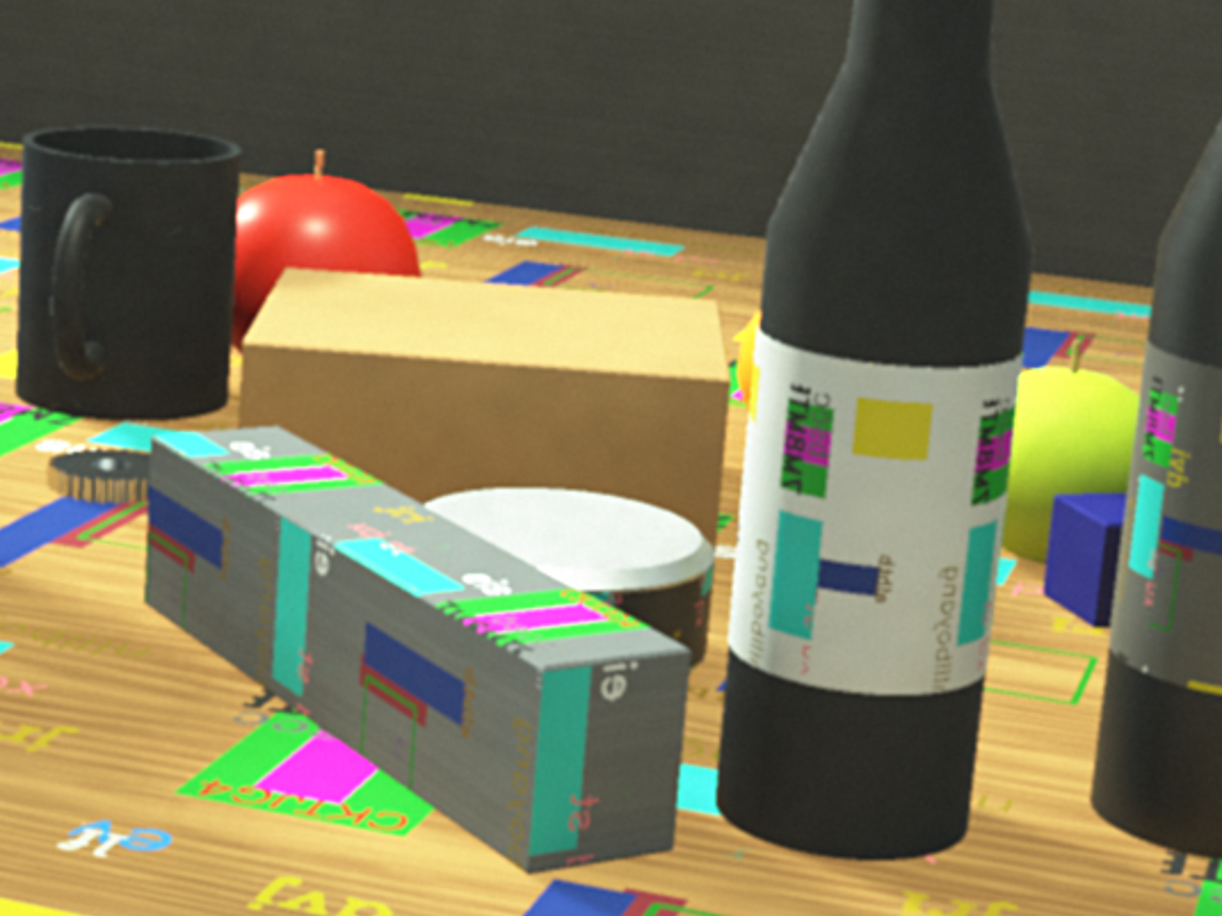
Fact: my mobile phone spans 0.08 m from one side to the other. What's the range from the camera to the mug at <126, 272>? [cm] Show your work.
Actual size ≈ 7.3 cm
Opposite edges: (19, 269), (233, 280)
Size in pixels = √((233 - 19)² + (280 - 269)²) = 214 px
Focal length ≈ 2990 px
Distance = focal length × actual size / size in pixels = 2990 × 7.3 / 214 = 102.0 cm
